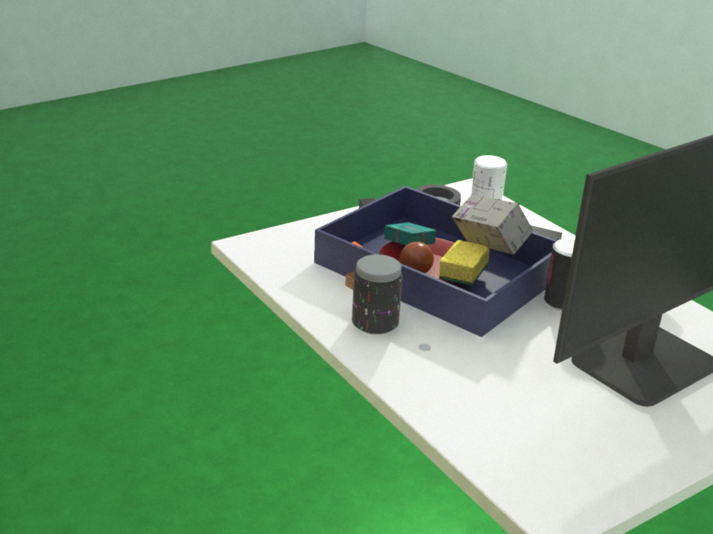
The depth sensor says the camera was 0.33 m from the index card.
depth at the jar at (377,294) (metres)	1.59
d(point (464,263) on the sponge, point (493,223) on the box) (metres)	0.09
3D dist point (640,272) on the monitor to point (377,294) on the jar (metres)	0.44
